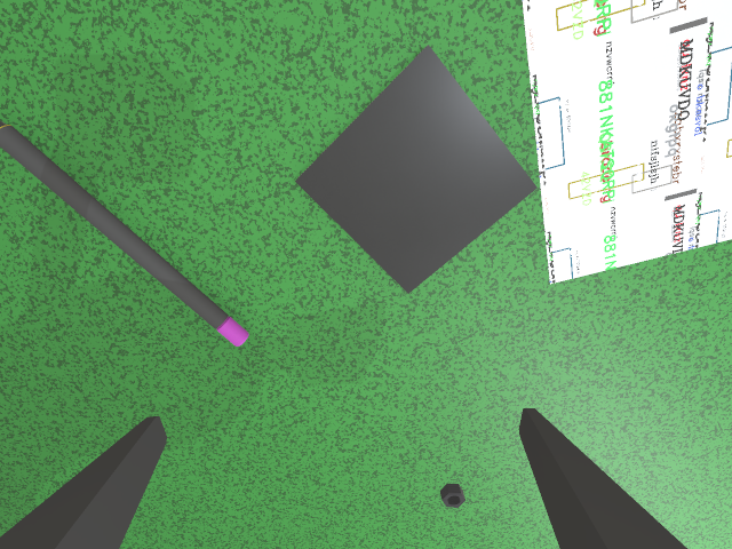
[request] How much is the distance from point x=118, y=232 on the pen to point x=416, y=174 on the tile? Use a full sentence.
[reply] Between point x=118, y=232 on the pen and point x=416, y=174 on the tile, the distance is 131 millimeters.
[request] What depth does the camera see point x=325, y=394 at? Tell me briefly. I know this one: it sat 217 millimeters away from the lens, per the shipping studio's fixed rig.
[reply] The depth of point x=325, y=394 is 217 millimeters.
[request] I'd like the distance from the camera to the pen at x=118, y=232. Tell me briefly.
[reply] The depth at the pen at x=118, y=232 is 170 millimeters.
